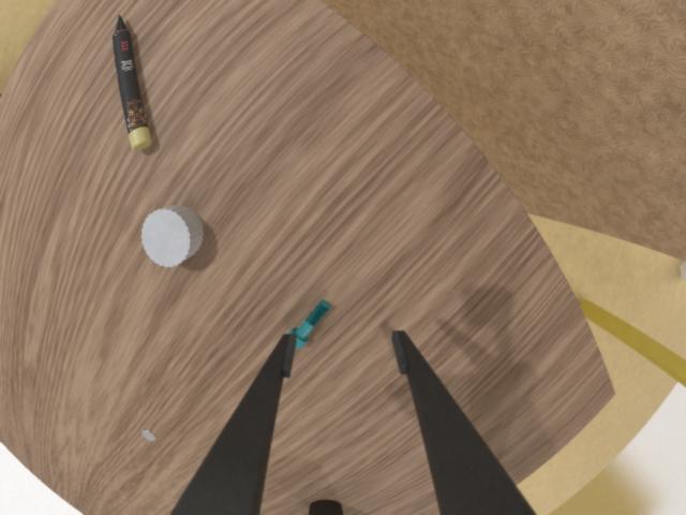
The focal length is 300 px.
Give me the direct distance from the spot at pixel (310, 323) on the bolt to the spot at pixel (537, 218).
about 1.247 m
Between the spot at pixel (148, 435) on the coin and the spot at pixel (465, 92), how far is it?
about 0.925 m
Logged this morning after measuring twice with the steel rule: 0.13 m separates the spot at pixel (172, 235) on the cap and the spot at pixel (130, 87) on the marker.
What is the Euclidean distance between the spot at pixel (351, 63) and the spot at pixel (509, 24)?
about 0.41 m
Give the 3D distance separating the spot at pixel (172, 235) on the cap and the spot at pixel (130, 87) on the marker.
0.13 m
